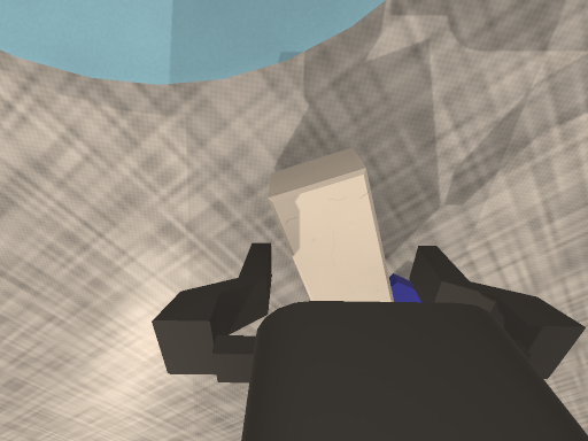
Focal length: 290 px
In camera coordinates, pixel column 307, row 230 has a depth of 106 mm.
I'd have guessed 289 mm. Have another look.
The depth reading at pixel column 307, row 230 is 106 mm.
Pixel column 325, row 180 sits 97 mm from the camera.
